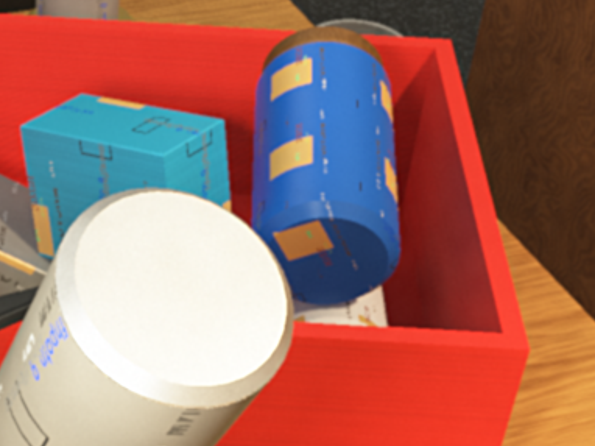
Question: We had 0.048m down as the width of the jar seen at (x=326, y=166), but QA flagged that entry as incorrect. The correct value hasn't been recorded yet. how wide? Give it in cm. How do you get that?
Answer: Distance: about 79.1 cm
Endpoints: (254, 169), (392, 161)
Size in pixels = sqrt((392 - 254)^2 + (169 - 161)^2) = 138 px
Focal length: about 1490 px
Real size = distance * size in pixels / focal length = 79.1 * 138 / 1490 = 7.3 cm
